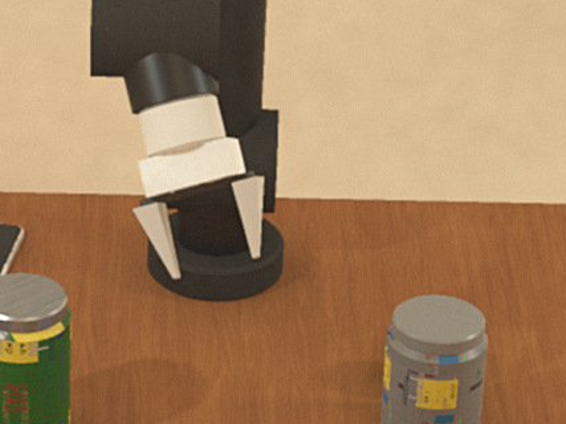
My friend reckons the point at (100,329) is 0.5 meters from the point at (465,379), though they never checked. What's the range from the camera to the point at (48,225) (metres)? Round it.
3 meters.
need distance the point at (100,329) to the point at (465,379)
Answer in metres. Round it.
0.4 meters.
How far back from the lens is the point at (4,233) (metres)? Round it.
3 meters.
